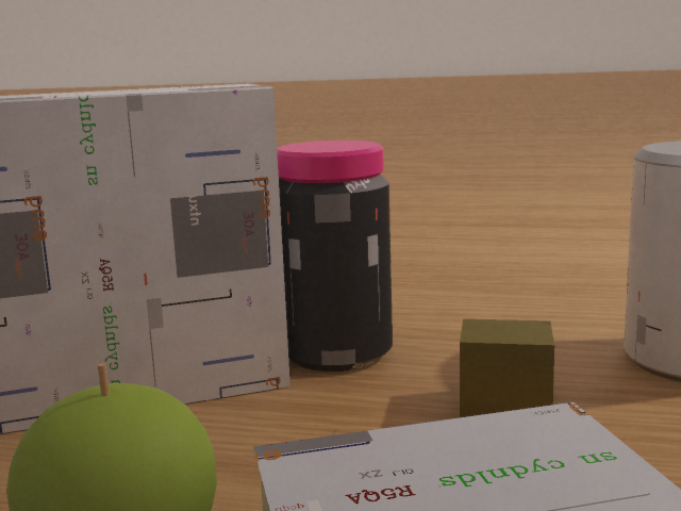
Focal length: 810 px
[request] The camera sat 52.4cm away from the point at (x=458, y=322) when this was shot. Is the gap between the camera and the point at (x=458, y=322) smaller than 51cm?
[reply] no
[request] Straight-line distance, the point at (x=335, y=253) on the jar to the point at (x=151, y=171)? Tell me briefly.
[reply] Straight line: 10.5cm.
